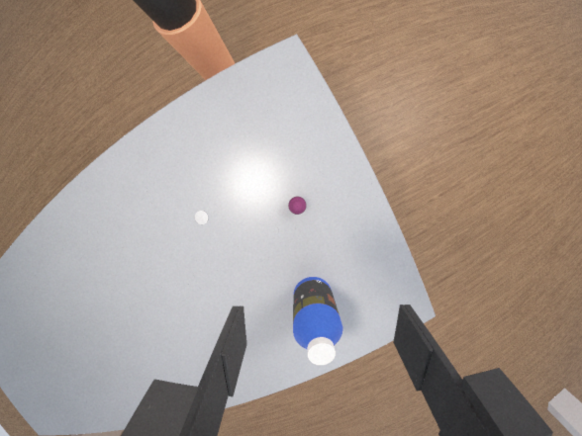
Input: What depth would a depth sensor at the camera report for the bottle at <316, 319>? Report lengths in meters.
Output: About 0.324 meters.
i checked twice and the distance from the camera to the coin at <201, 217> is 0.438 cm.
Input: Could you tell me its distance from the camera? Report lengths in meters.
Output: 0.438 cm can't be right. It looks like about 0.438 meters.
